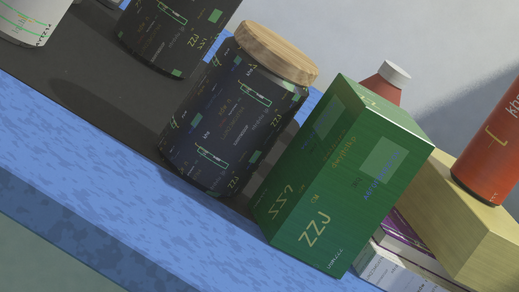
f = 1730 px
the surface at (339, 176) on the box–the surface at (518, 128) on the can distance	21 centimeters.
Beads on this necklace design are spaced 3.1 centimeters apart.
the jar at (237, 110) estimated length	13 centimeters.
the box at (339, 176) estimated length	14 centimeters.
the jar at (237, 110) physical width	8 centimeters.
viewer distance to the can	145 centimeters.
